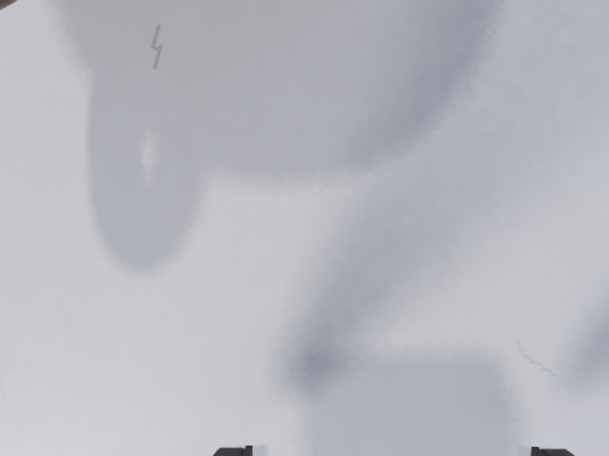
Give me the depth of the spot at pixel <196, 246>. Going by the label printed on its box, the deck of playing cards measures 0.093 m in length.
Approx. 0.101 m
